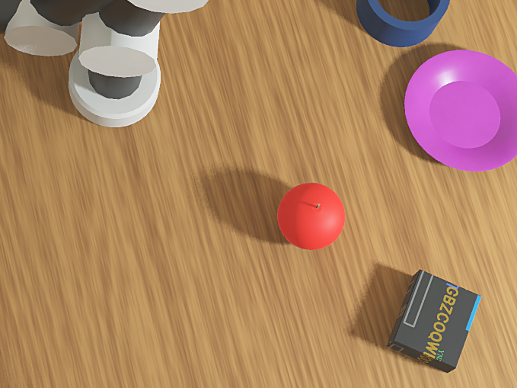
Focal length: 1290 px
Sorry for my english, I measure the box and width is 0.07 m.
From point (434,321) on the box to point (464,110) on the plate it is 0.24 m.
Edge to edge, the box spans 0.07 m.
